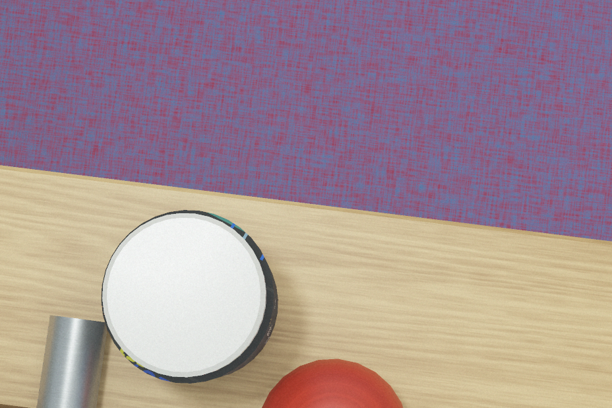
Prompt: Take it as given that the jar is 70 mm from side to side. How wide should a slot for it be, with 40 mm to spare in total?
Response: That would be 110 mm.

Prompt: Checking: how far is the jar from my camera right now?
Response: That's 634 mm.

